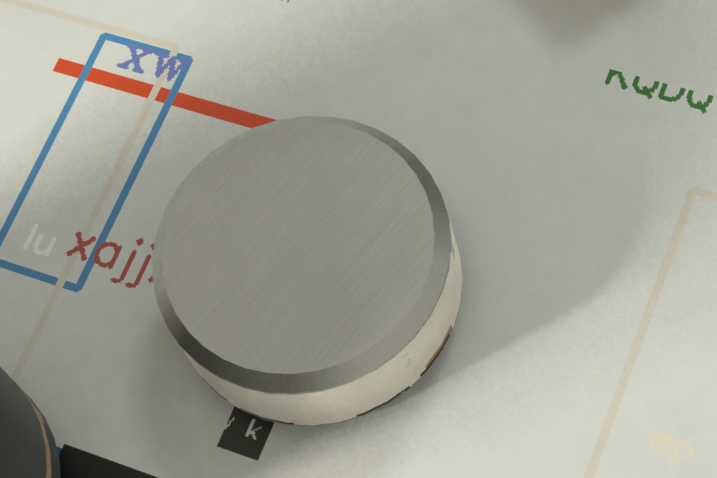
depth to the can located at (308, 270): 496 mm.
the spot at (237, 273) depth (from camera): 499 mm.
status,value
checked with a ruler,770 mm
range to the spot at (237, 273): 770 mm.
